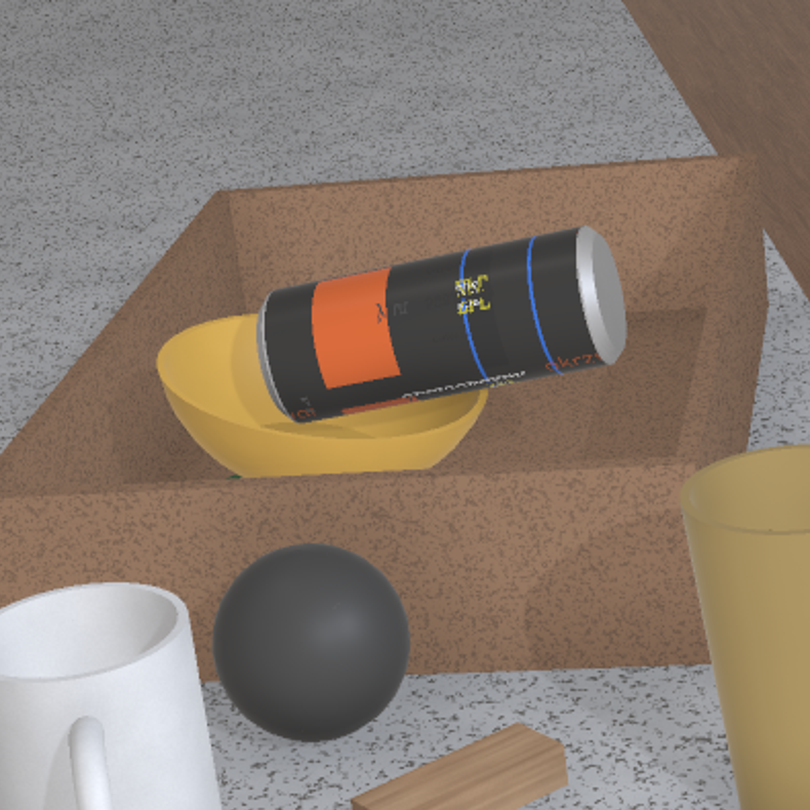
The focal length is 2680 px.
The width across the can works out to 2 inches.
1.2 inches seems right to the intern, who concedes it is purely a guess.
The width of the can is 2 inches.
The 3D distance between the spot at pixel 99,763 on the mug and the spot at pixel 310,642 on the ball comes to 5.2 inches.
